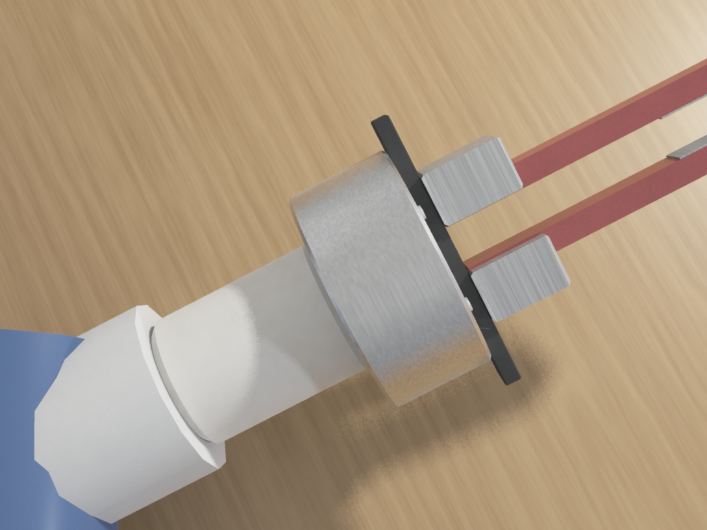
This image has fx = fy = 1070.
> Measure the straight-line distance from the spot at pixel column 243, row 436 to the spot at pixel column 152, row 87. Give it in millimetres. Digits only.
161
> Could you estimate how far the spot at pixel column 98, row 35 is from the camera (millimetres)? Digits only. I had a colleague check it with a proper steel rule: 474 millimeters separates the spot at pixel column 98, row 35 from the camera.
474
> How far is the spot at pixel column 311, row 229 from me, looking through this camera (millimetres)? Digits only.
325
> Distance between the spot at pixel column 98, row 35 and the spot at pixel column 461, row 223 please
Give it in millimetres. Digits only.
182
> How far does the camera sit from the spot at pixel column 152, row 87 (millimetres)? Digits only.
467
